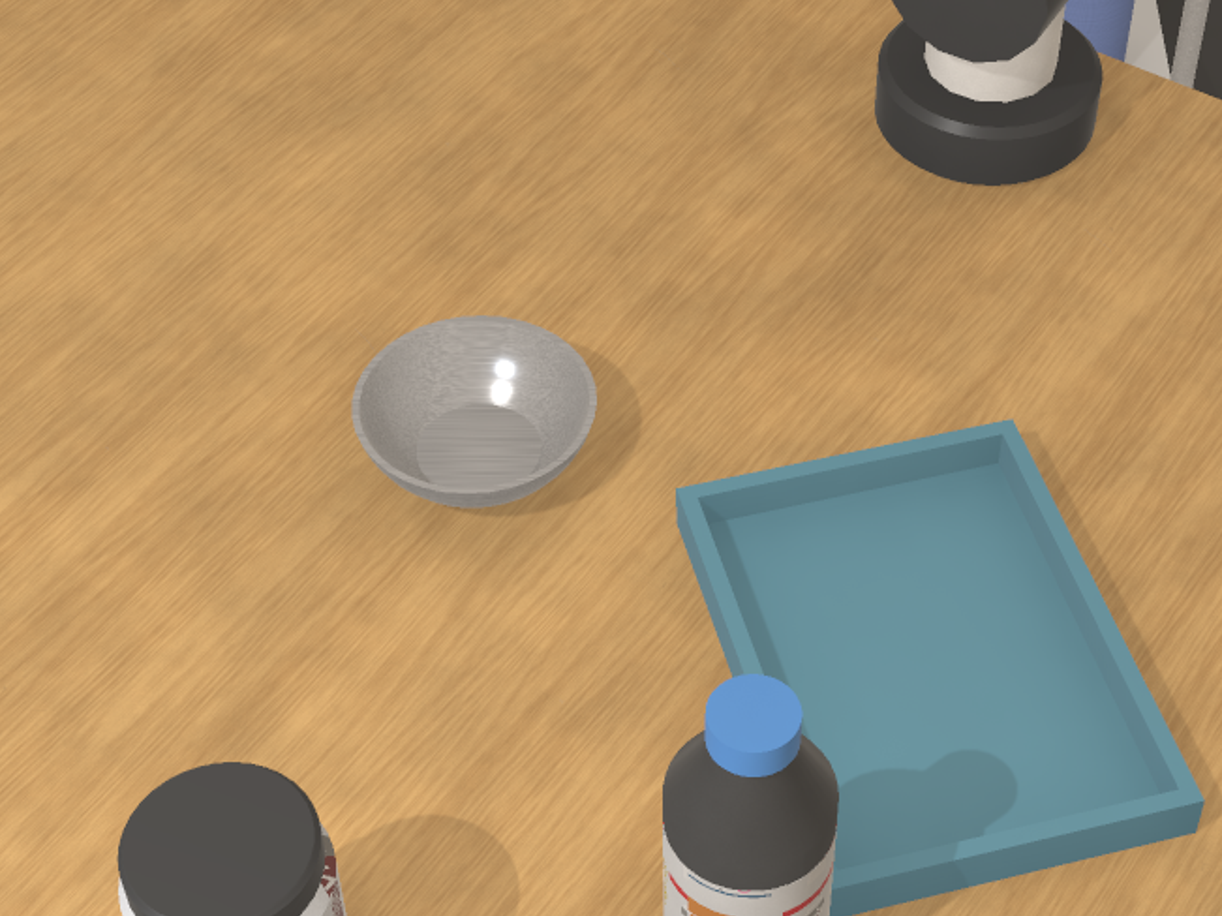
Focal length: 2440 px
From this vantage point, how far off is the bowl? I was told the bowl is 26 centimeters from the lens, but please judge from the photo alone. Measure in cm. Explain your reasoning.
Real size ~ 9.9 cm
Opposite edges: (351, 412), (594, 412)
Size in the image = 594 - 351 = 243 px
Depth = focal length * real size / size in the image = 2440 * 9.9 / 243 = 99.4 cm
